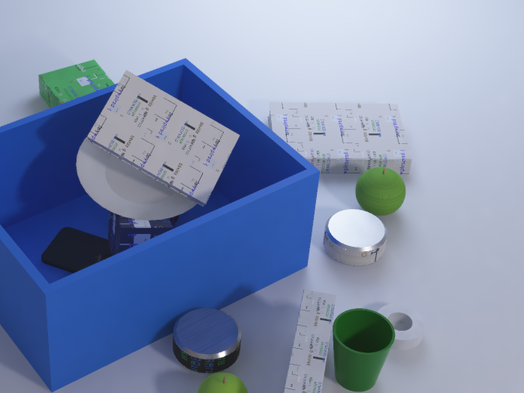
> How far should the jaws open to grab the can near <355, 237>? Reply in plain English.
Somewhere near 8 cm.
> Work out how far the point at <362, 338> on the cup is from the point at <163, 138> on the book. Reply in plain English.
My estimate is 36 cm.
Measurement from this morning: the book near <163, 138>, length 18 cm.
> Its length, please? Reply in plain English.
18 cm end to end.
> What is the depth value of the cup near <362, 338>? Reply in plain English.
It's 151 cm away.
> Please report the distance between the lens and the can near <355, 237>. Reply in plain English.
166 cm from the camera.
